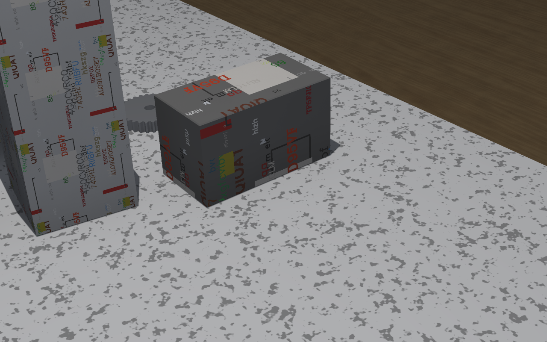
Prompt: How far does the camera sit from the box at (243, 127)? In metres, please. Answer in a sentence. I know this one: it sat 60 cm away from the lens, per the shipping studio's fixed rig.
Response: Along the camera's viewing axis, the box at (243, 127) is 0.6 meters out.

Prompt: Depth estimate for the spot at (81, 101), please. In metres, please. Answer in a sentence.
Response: The range from the camera to the spot at (81, 101) is 0.556 meters.

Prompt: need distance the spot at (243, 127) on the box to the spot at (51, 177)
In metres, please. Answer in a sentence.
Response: The spot at (243, 127) on the box and the spot at (51, 177) are 0.136 meters apart.

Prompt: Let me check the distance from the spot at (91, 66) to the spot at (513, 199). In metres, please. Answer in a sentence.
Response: In the real scene, the spot at (91, 66) and the spot at (513, 199) are separated by 0.308 meters, point to point.

